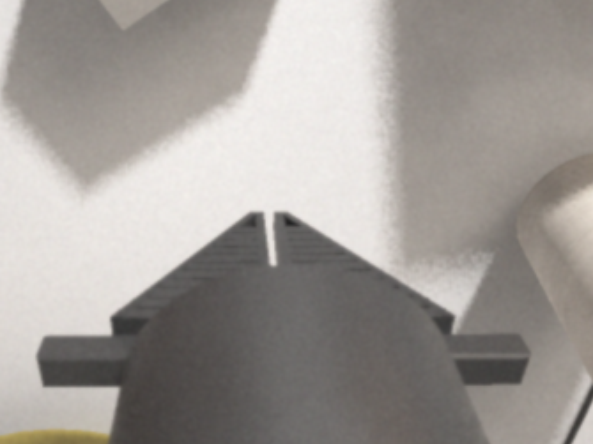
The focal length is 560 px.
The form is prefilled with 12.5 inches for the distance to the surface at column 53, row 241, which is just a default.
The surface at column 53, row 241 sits 9.3 inches from the camera.
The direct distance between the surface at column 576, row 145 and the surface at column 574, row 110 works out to 0.6 inches.
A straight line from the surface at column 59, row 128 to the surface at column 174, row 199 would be 2.1 inches long.
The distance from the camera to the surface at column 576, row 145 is 9.3 inches.
